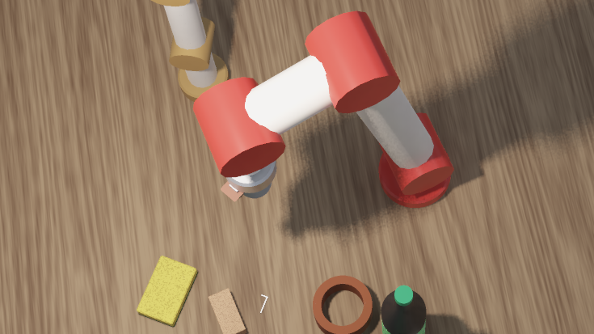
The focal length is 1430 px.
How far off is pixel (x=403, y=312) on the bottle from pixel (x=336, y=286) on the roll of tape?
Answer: Roughly 0.26 m in a straight line.
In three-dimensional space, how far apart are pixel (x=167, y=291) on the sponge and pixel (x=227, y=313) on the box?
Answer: It's about 0.12 m.
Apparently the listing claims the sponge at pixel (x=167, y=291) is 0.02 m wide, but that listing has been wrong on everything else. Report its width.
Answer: Roughly 0.07 m.
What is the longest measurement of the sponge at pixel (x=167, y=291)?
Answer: Estimated 0.11 m.
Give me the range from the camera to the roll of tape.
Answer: Roughly 2.58 m from the viewpoint.
